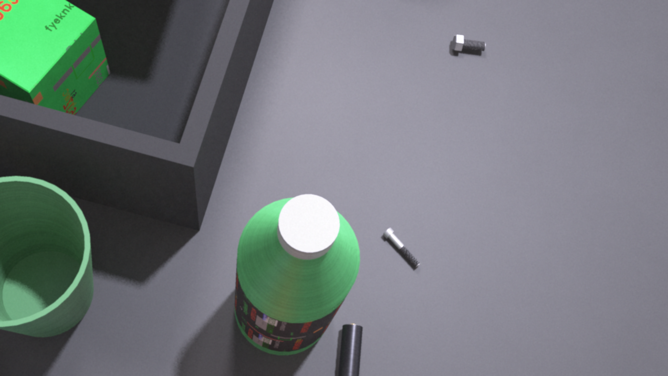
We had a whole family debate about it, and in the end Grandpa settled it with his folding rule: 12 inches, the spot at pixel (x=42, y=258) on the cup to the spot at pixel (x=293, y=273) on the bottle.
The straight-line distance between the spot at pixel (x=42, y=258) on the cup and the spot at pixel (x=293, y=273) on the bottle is 12 inches.
